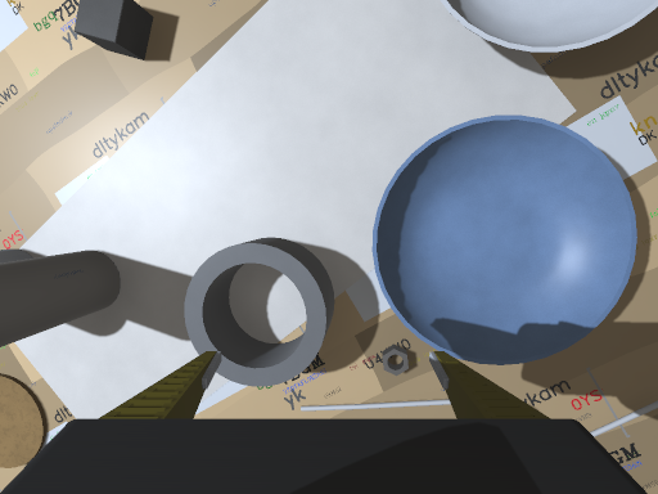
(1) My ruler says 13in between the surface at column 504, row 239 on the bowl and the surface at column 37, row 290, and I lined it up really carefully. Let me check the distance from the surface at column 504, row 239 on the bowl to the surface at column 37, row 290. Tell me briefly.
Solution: 13in, as you mentioned.
